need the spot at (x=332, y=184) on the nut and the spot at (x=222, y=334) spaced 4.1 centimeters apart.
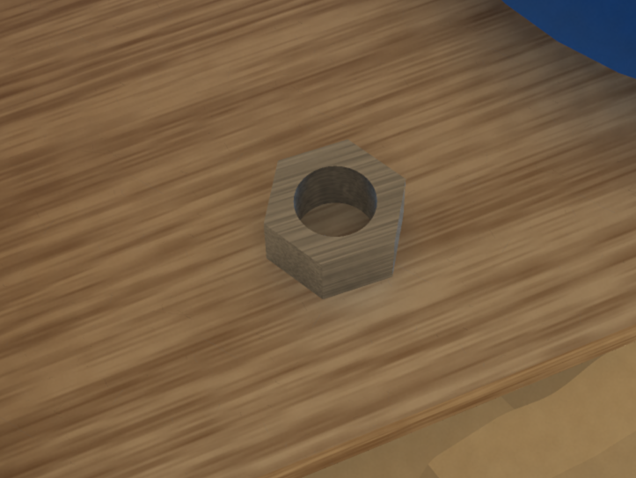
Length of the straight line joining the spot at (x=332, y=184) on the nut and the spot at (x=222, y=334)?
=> 4.7 centimeters
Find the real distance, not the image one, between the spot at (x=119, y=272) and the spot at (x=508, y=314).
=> 9.7 centimeters
